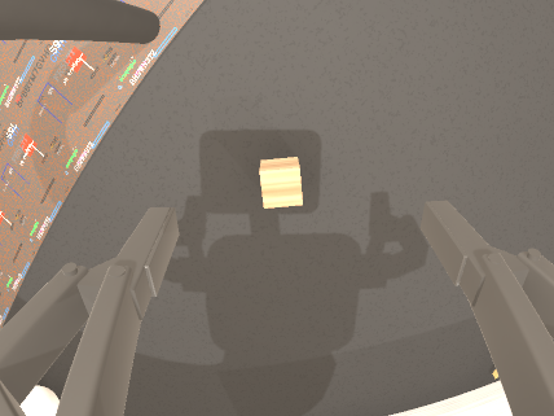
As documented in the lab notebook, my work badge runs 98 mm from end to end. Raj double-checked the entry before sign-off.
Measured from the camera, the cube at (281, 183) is 187 mm away.
